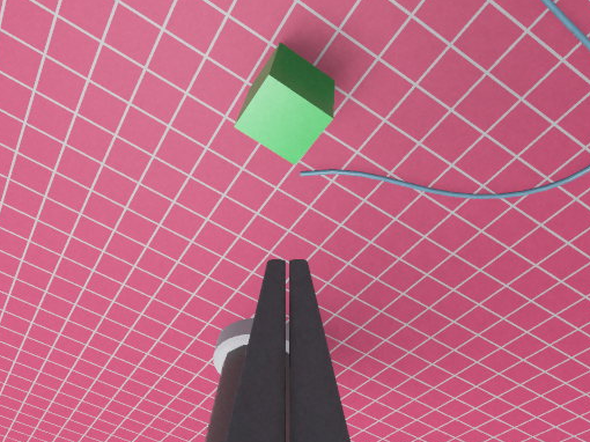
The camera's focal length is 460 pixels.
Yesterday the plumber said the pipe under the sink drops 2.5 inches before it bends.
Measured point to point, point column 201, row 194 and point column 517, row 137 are 8.1 inches apart.
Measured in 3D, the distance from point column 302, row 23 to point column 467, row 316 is 10.4 inches.
